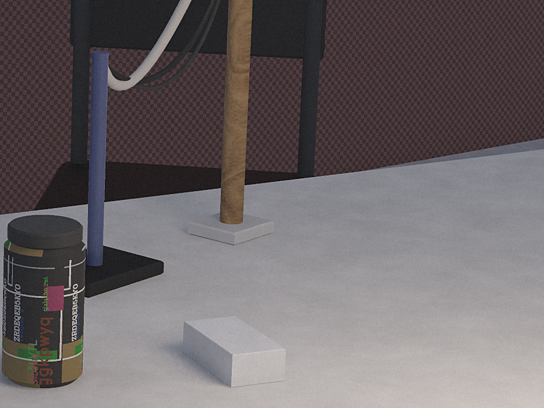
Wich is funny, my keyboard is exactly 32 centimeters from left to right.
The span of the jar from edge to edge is 7 centimeters.
